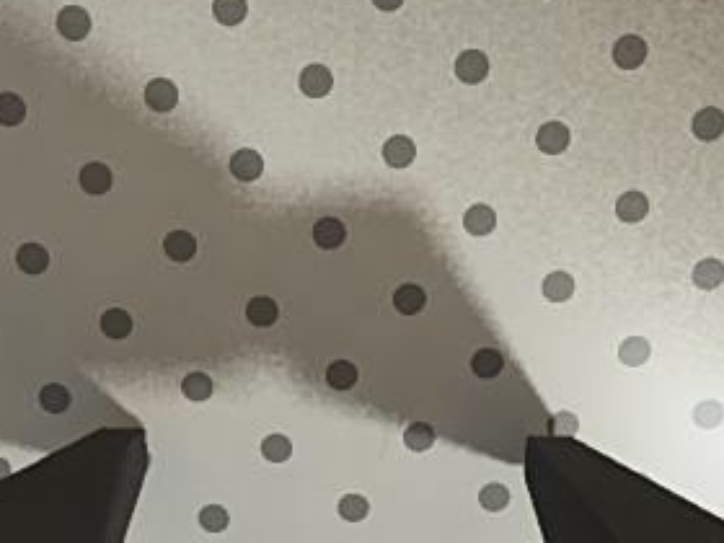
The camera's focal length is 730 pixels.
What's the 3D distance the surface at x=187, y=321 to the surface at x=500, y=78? About 6.4 cm
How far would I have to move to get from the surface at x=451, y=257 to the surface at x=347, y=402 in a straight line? About 3 cm
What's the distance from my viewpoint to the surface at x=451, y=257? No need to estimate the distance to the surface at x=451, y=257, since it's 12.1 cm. 12.1 cm
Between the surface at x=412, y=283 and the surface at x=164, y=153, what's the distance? About 4.6 cm
